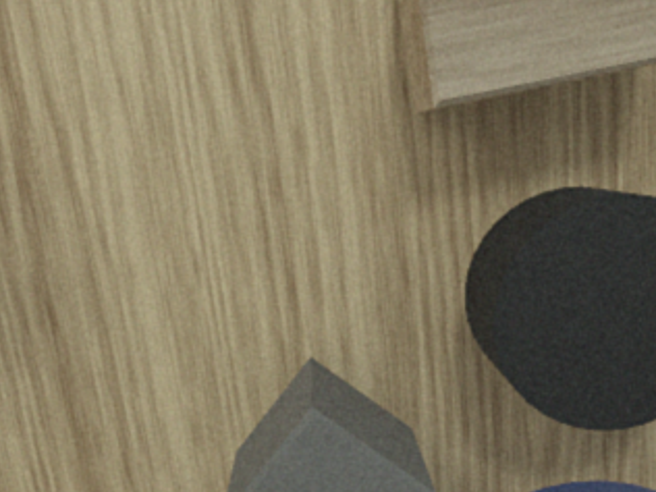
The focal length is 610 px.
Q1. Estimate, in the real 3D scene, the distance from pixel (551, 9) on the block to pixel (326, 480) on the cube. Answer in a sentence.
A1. It's about 0.093 m.

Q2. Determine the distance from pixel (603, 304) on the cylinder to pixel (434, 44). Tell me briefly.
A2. Estimated: 0.057 m.

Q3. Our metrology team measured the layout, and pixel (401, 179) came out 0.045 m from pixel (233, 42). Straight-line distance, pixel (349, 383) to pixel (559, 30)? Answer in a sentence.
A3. It comes to 0.083 m.

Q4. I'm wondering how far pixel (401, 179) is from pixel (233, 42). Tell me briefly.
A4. 0.045 m

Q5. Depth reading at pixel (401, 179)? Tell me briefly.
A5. Depth: 0.133 m.

